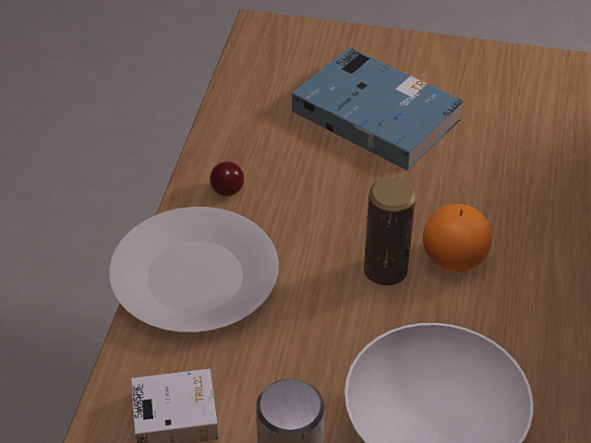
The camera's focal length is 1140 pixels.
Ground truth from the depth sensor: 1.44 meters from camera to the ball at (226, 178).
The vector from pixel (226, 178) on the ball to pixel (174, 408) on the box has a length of 0.35 meters.
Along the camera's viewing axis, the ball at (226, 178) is 1.44 meters out.
